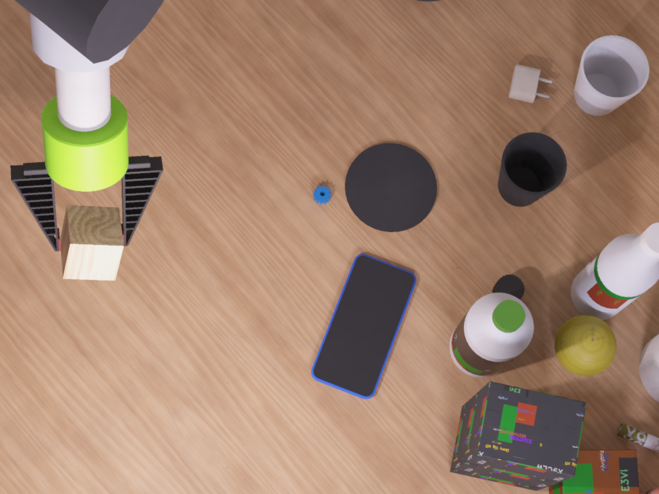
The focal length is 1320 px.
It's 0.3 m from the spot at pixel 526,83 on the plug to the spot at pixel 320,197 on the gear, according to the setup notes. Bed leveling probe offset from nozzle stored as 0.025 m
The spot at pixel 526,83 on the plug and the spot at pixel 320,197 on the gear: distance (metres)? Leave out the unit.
0.3
